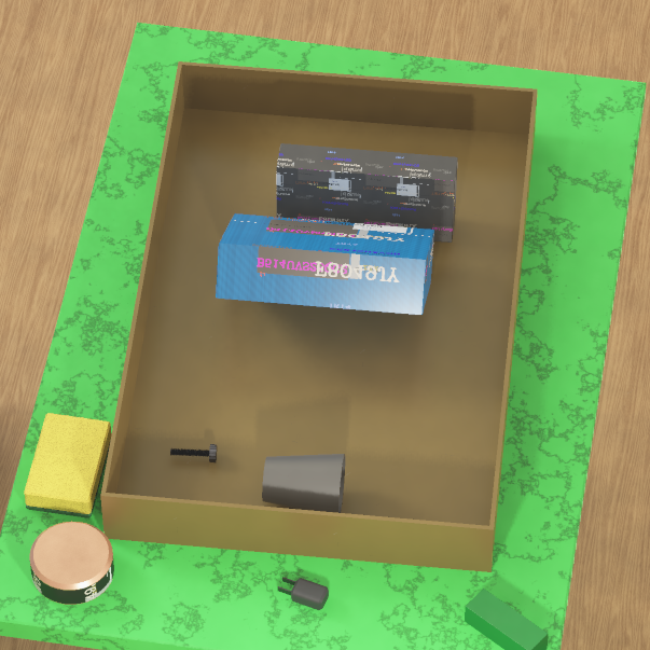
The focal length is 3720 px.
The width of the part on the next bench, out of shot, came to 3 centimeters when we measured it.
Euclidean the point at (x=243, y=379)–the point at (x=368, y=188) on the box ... 26 centimeters
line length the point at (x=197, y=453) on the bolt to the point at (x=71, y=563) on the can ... 20 centimeters
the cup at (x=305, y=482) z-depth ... 381 centimeters
